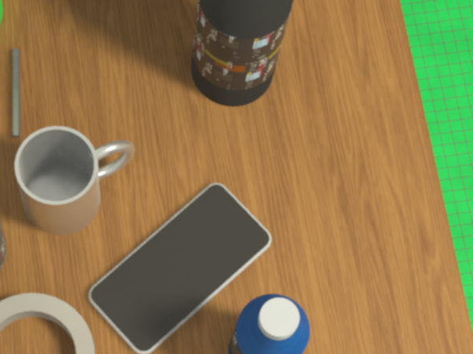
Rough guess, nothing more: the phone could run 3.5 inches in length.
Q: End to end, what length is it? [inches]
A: 6.2 inches.
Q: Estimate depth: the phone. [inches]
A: 46.4 inches.
